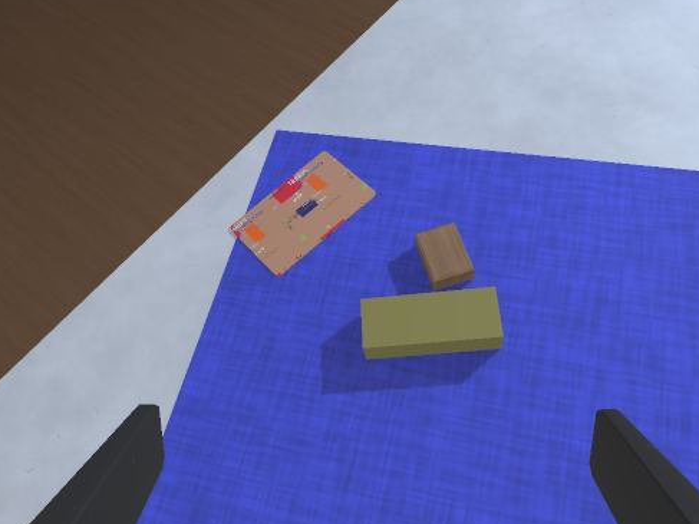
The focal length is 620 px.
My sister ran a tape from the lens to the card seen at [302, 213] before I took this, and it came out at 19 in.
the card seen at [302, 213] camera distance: 19 in.
